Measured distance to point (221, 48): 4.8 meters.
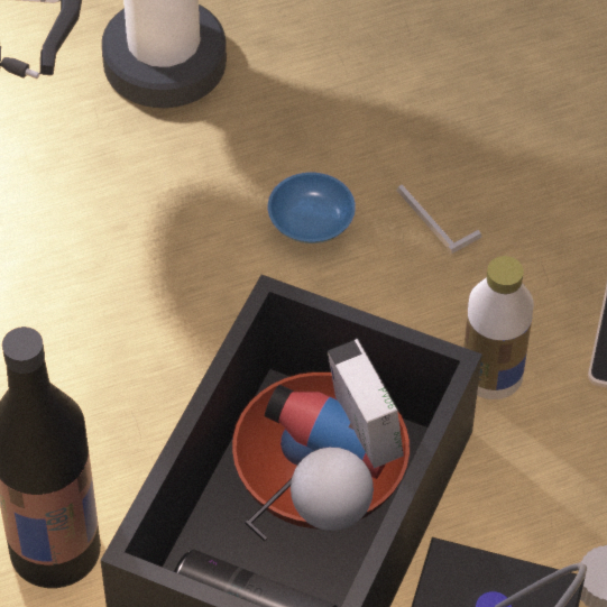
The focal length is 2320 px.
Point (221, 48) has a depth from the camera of 4.8 meters.
